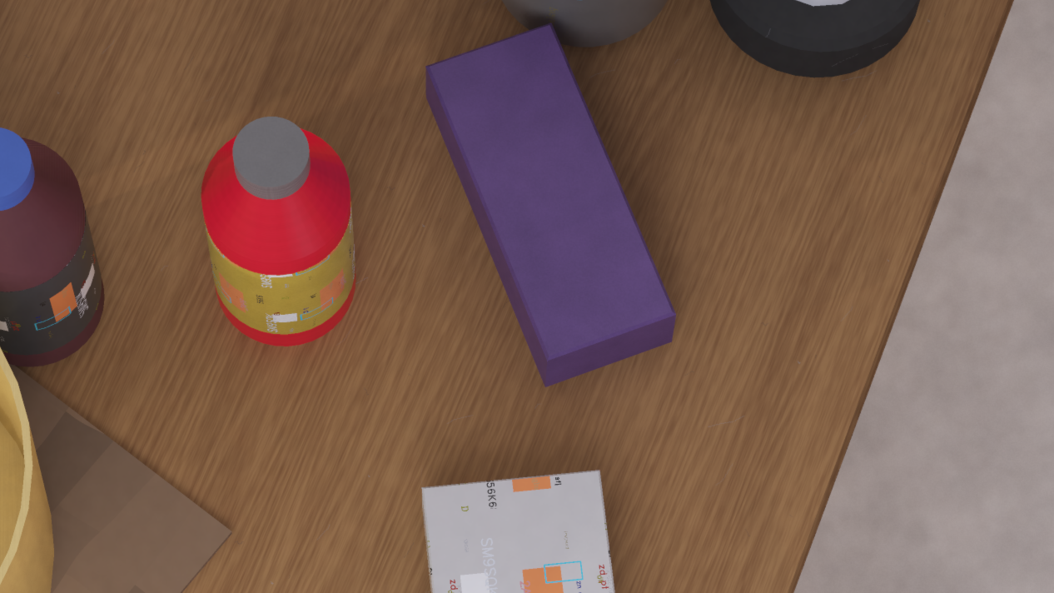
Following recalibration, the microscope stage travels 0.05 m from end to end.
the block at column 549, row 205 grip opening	0.06 m
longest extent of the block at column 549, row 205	0.15 m
